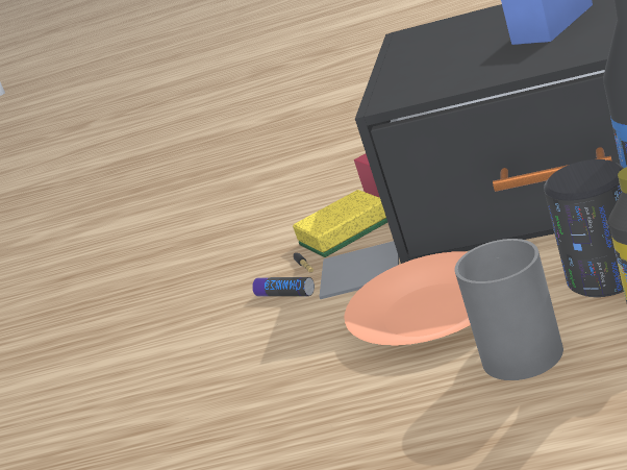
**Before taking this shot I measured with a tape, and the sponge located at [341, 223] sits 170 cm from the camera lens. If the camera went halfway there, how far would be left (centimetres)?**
85 cm

